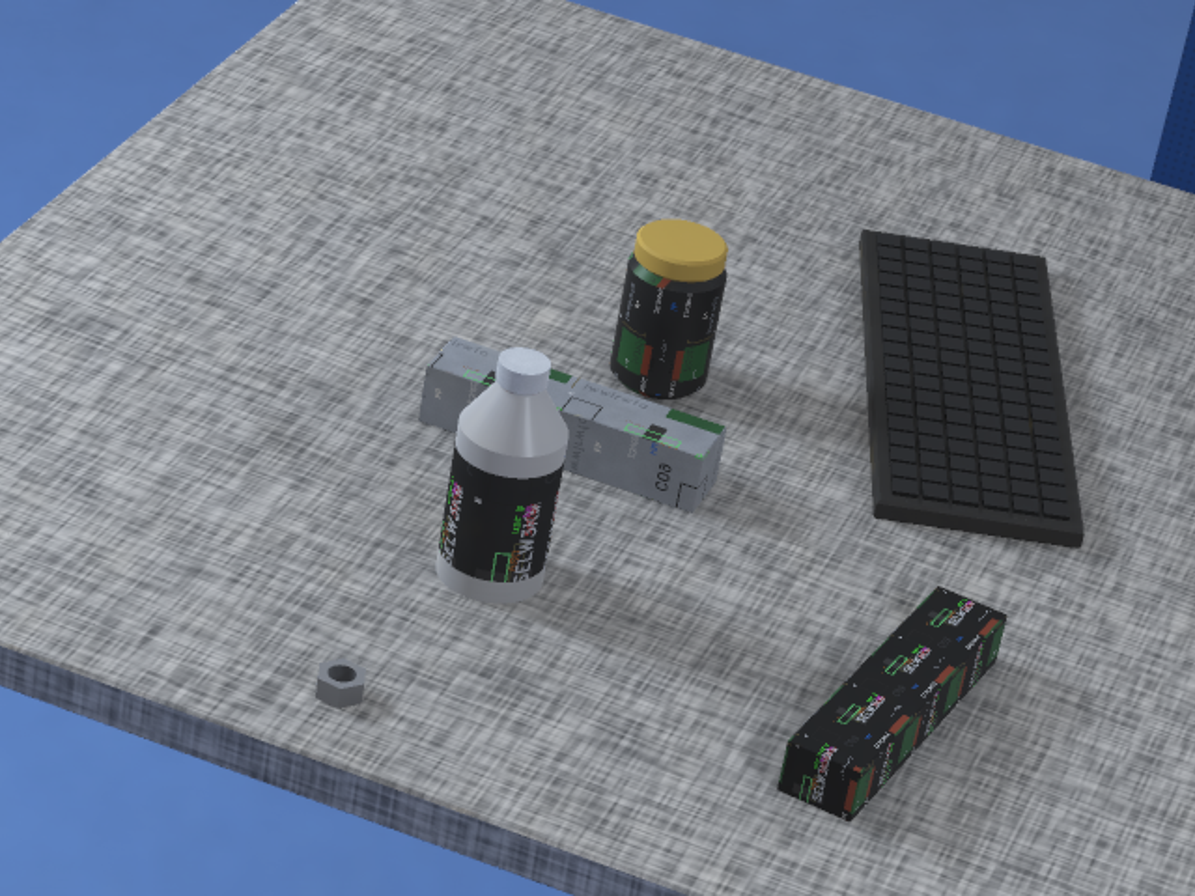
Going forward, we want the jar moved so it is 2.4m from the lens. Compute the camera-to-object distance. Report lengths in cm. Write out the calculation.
Actual span ≈ 6.1 cm
Edge pixels: (622, 301), (718, 318)
Apparent span = √((718 - 622)² + (318 - 301)²) = 97 px
Focal length ≈ 3880 px
Distance = focal length · actual span / apparent span = 3880 · 6.1 / 97 = 244.0 cm
